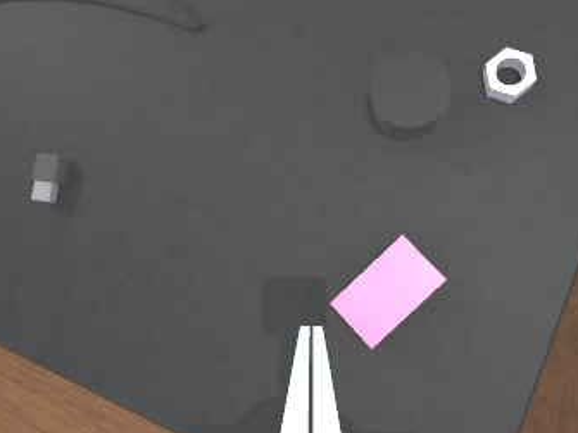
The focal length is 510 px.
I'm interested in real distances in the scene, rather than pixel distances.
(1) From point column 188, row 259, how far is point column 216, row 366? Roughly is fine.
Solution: Estimated: 3 in.
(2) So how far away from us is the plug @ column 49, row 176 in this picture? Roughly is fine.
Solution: It's 14 in away.
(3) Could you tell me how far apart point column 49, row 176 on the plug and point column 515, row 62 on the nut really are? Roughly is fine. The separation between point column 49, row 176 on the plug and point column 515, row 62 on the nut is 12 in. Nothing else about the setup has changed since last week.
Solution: It comes to 12 in.
